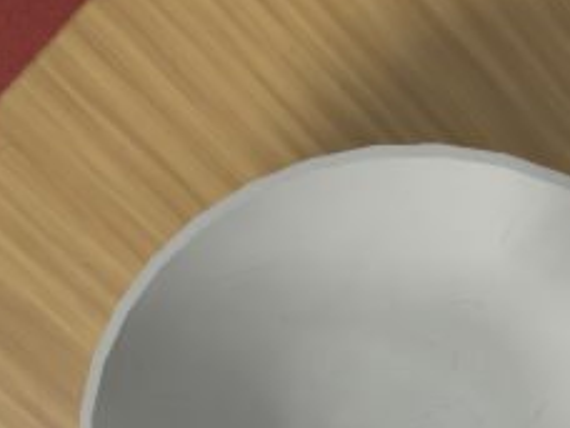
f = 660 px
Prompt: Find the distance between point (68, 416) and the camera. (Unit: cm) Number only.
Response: 22.5

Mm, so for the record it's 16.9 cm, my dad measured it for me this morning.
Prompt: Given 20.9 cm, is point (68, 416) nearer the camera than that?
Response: Yes

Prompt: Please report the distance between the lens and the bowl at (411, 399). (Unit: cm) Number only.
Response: 15

